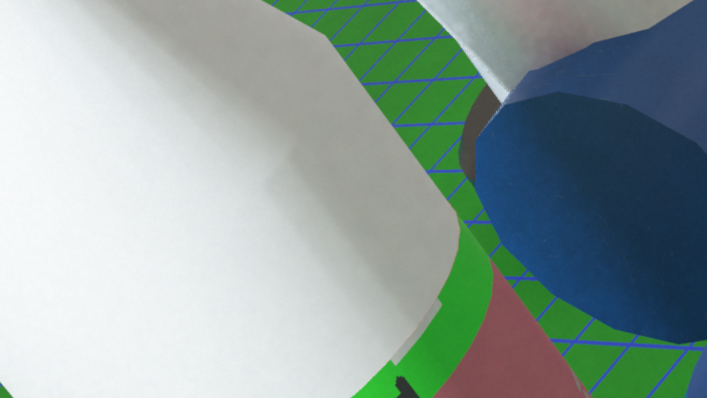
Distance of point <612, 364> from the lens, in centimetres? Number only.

74.9

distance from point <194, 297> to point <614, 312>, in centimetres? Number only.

17.1

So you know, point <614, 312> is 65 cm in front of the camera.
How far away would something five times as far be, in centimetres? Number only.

325

